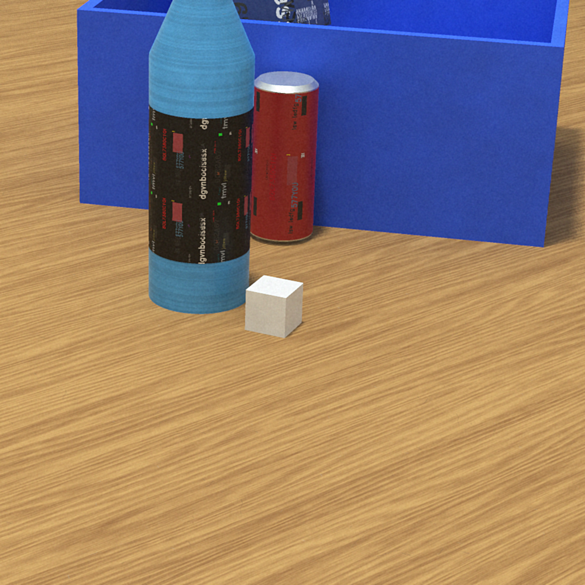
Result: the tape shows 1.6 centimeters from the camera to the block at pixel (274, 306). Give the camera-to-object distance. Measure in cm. 1.6 centimeters can't be right. It looks like about 118 centimeters.
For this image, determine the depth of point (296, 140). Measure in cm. 132.1 centimeters.
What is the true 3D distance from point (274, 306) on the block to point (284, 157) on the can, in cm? 18.7 centimeters.
